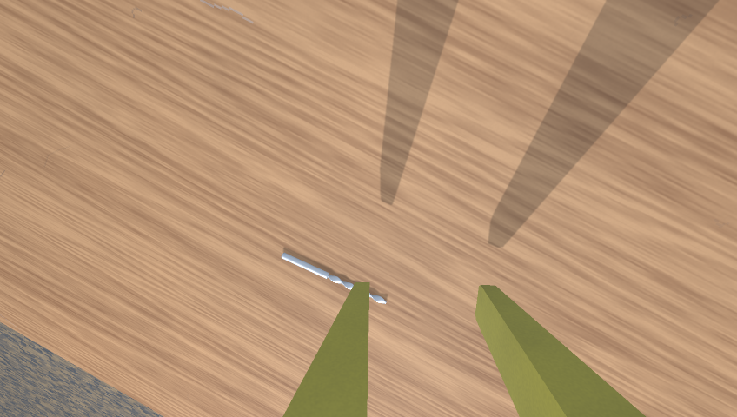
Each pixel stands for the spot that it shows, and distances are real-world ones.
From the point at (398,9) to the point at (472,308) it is 12 centimetres.
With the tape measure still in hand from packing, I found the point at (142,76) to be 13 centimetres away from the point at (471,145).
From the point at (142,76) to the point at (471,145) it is 13 centimetres.
